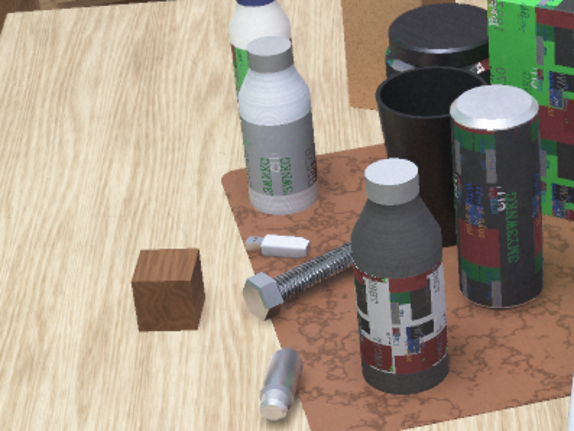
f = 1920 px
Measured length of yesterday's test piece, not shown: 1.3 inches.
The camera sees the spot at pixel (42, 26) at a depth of 63.7 inches.
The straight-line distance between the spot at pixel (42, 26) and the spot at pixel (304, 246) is 17.9 inches.
